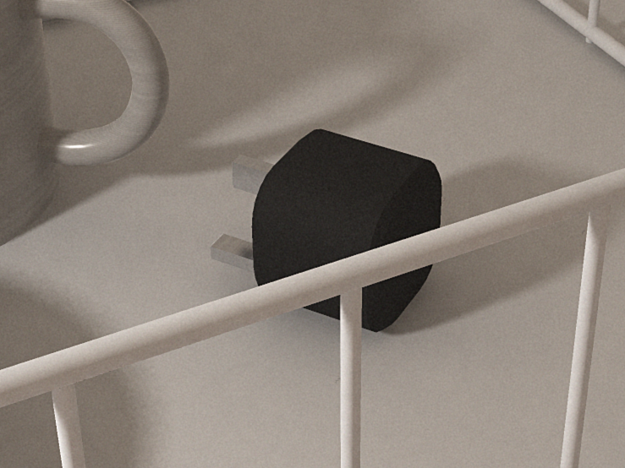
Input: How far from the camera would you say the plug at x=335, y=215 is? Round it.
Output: 38 cm or so.
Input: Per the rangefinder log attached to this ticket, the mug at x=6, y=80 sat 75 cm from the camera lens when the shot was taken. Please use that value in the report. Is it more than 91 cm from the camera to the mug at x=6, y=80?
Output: nope
